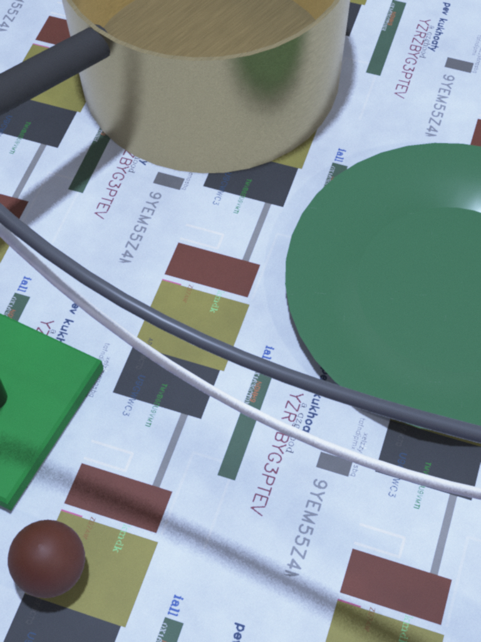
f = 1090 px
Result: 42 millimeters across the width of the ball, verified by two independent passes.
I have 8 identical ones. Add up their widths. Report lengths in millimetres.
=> 336
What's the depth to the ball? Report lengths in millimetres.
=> 589
